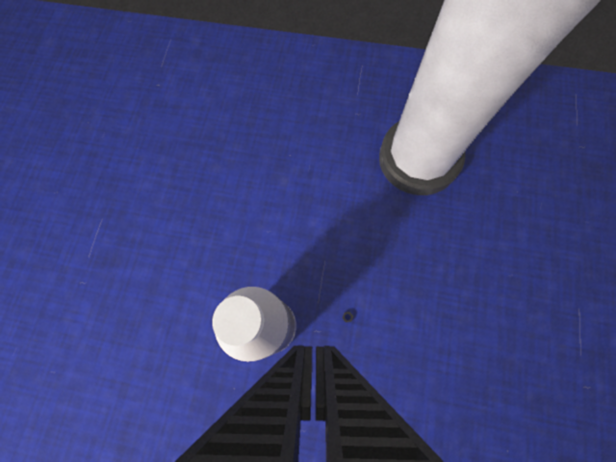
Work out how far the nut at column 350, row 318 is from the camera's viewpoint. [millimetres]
350 mm
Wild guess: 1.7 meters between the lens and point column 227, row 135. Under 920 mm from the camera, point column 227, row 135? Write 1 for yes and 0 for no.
1
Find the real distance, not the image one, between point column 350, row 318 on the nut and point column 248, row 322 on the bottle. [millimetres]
159 mm
